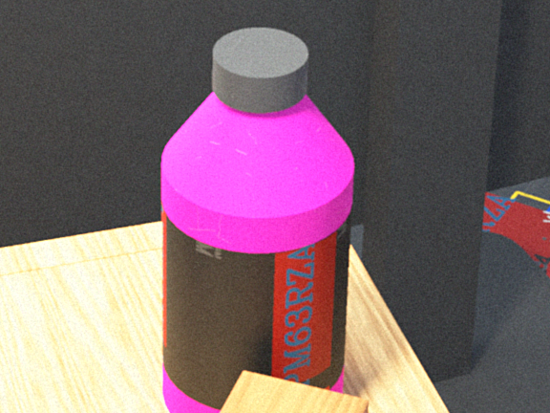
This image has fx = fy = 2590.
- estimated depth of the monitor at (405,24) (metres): 1.22
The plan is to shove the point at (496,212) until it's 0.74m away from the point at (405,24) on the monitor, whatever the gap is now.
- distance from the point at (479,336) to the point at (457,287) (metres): 0.07
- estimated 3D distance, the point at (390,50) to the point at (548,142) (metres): 0.14
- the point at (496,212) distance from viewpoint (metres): 1.51
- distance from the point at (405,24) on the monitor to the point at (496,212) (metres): 0.31
